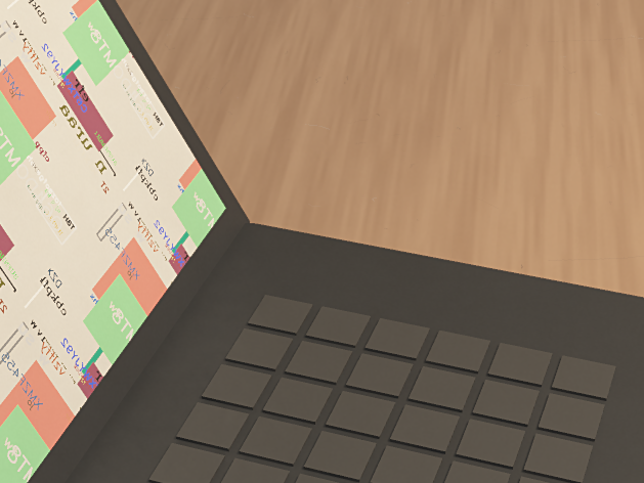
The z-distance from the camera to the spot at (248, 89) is 63.4cm.
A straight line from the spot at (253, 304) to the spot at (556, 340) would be 9.5cm long.
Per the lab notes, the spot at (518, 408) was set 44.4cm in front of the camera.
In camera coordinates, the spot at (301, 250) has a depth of 51.3cm.
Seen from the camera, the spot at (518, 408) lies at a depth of 44.4cm.
